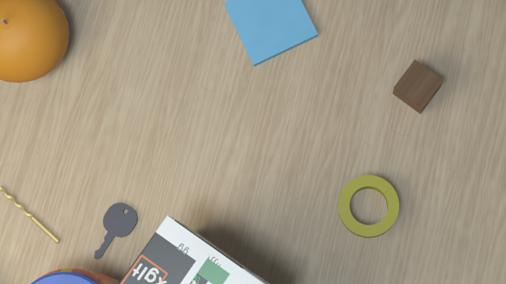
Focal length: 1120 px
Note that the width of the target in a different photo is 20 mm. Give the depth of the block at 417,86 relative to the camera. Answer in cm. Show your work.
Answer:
Real size ≈ 3.2 cm
Opposite edges: (402, 75), (432, 97)
Apparent size = √((432 - 402)² + (97 - 75)²) = 37 px
Distance = focal length × real size / apparent size = 1120 × 3.2 / 37 = 96.9 cm
